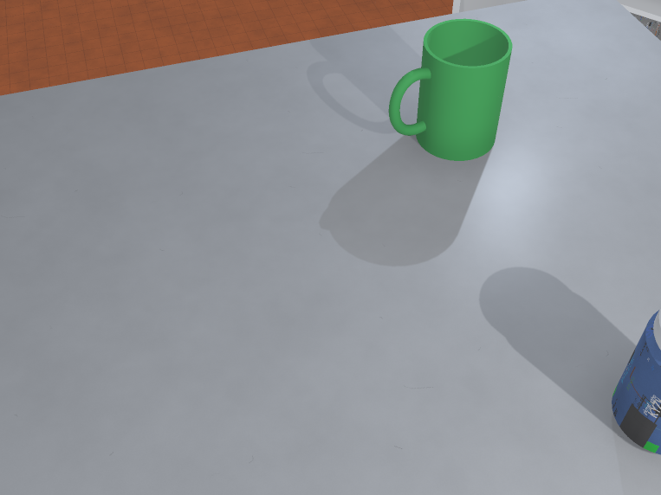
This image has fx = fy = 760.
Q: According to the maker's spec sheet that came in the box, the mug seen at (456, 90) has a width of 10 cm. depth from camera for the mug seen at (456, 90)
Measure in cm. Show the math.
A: Actual size ≈ 10.0 cm (from the question)
Endpoints: (401, 78), (503, 97)
Size in the image = √((503 - 401)² + (97 - 78)²) = 104 px
Distance = focal length · actual size / size in the image = 760 · 10.0 / 104 = 73.1 cm
